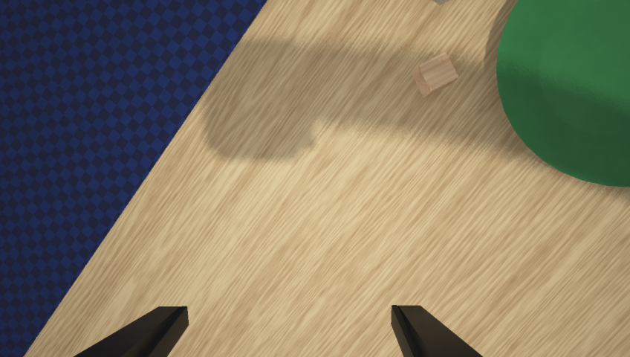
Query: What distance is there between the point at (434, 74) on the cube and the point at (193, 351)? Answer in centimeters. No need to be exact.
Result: 45 cm
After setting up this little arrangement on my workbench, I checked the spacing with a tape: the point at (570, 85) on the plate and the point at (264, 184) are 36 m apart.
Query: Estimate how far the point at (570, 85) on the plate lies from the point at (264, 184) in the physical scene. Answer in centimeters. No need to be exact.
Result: 36 m can't be right. It looks like about 36 cm.
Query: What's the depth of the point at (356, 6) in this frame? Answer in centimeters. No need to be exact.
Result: 33 cm
